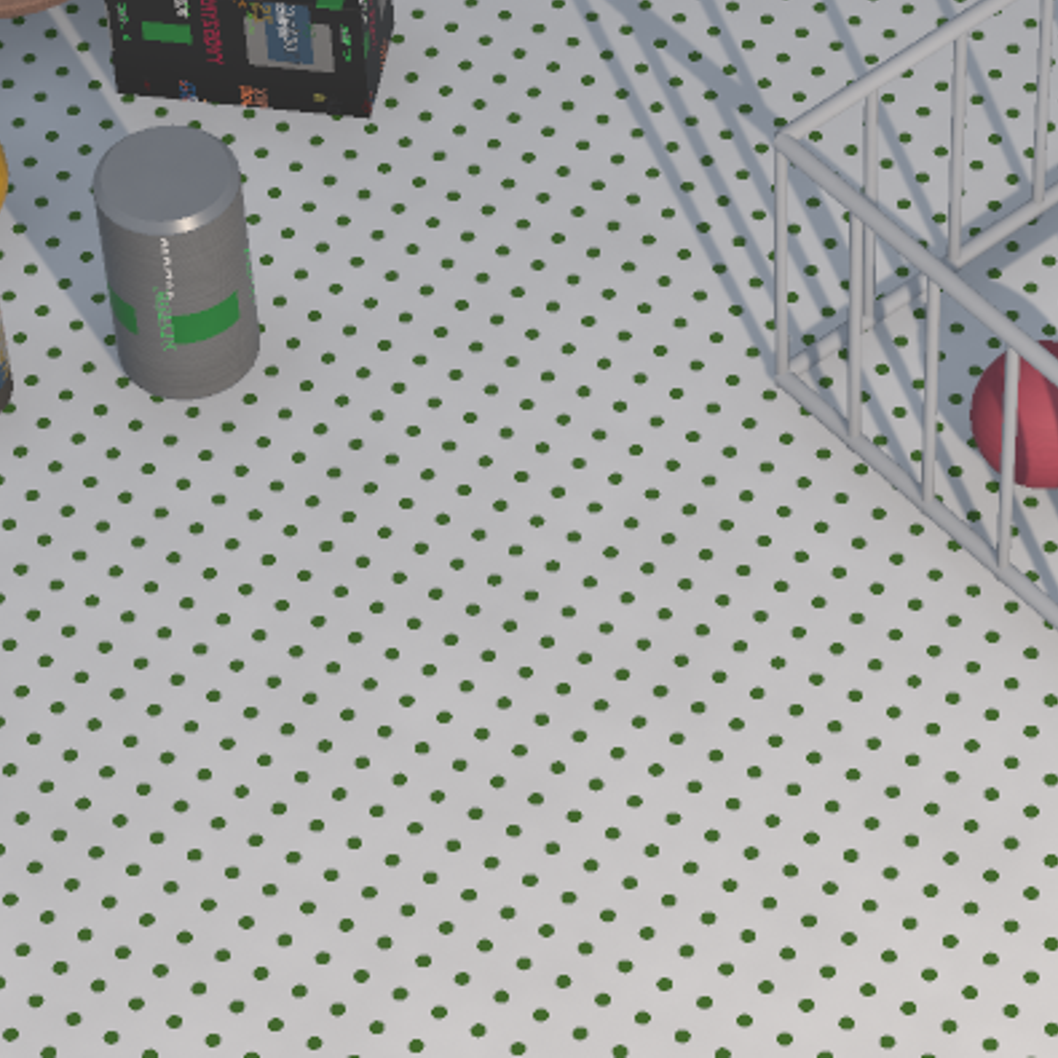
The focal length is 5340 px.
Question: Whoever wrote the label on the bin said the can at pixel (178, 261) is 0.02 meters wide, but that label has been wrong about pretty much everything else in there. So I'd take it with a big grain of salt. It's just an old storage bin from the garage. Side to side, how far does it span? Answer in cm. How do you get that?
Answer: Distance ≈ 239.3 cm
Edge pixels: (105, 271), (246, 254)
Size in pixels = √((246 - 105)² + (271 - 254)²) = 142 px
True size = distance · size in pixels / focal length = 239.3 · 142 / 5340 = 6.4 cm
